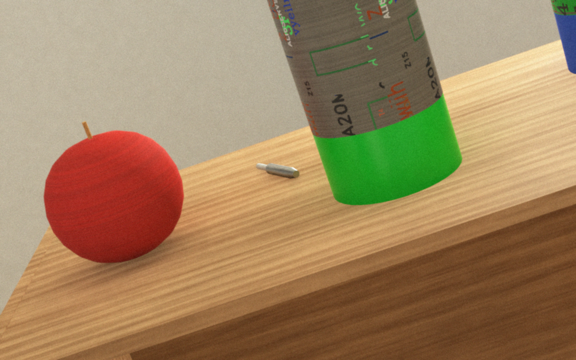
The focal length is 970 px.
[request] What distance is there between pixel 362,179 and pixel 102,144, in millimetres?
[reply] 147 millimetres.
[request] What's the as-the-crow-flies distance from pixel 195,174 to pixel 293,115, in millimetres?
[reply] 4687 millimetres.
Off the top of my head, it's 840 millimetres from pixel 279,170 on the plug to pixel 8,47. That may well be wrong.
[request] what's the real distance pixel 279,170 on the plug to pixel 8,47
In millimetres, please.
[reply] 3855 millimetres.
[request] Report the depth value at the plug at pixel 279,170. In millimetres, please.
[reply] 618 millimetres.
